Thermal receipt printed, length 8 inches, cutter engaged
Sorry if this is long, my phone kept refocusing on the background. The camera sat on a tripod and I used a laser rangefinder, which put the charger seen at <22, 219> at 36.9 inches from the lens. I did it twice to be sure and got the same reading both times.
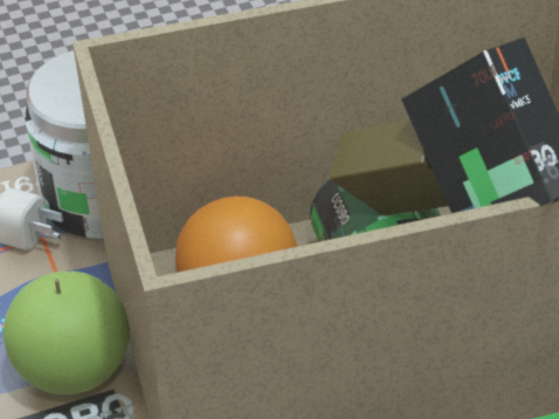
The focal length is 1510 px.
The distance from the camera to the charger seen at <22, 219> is 36.9 inches.
